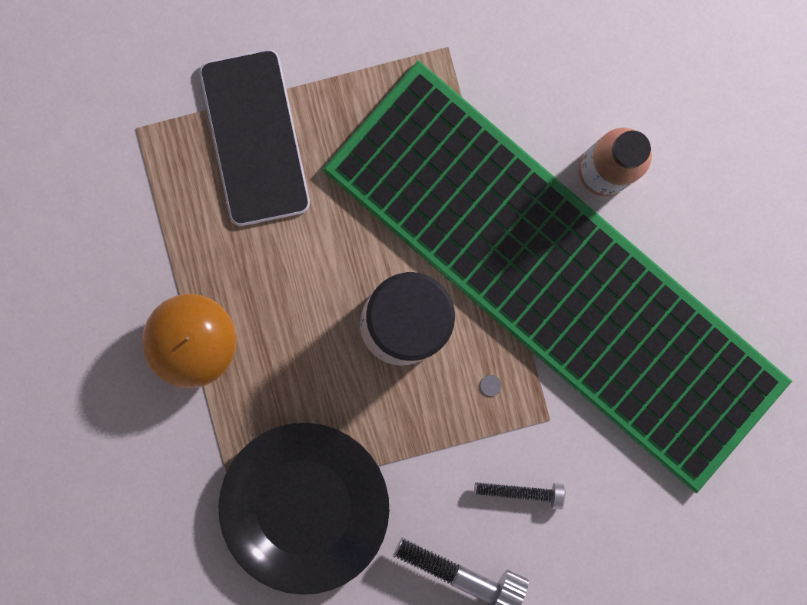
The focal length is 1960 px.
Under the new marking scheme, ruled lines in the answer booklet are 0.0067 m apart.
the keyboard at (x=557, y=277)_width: 0.13 m
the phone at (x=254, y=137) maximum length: 0.15 m
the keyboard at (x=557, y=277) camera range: 1.72 m
